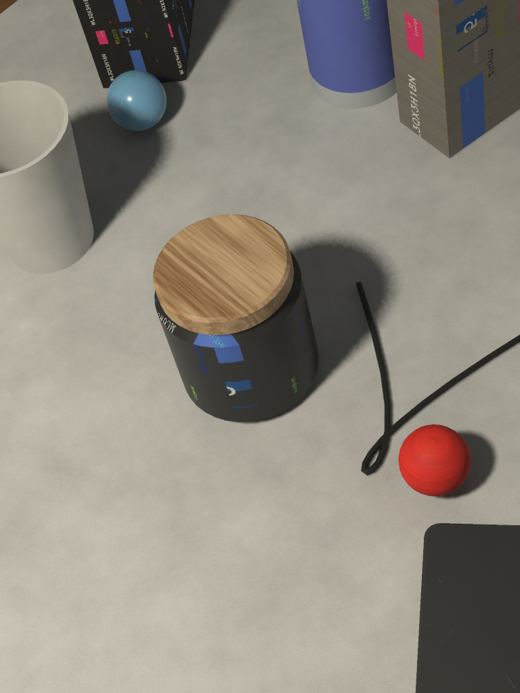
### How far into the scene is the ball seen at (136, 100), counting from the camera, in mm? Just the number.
925

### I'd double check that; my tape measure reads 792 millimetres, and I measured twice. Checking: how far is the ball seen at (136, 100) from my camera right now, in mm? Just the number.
792

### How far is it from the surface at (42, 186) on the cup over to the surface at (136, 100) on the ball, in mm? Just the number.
119

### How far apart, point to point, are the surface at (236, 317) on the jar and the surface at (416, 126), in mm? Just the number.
225

